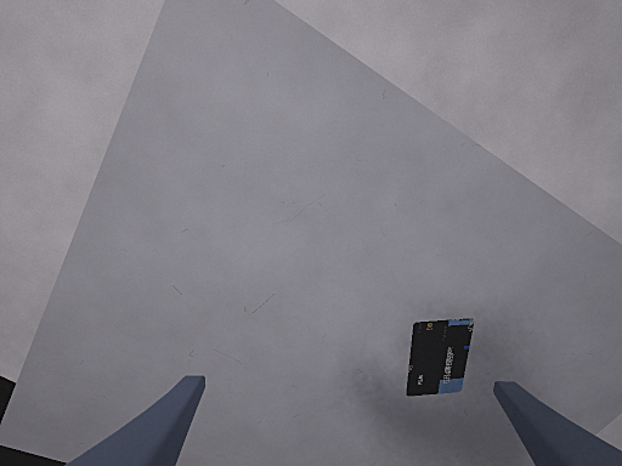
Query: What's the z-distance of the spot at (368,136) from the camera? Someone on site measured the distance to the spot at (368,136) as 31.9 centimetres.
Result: 31.9 centimetres
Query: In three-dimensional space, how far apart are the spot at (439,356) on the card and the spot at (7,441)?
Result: 53.8 centimetres
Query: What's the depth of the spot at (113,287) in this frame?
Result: 35.9 centimetres
